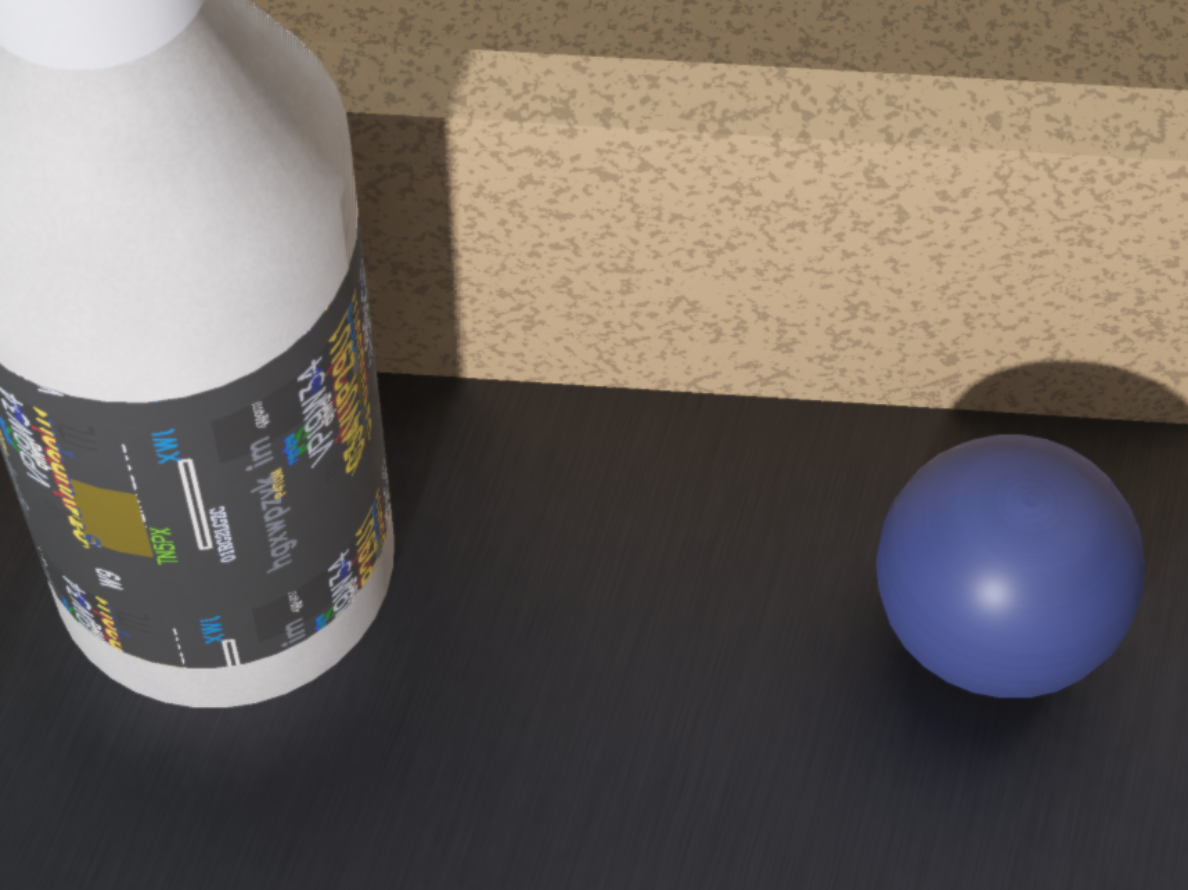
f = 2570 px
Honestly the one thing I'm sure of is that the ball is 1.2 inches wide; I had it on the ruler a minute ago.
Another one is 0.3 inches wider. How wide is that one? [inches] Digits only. 1.5
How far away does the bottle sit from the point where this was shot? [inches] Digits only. 9.6
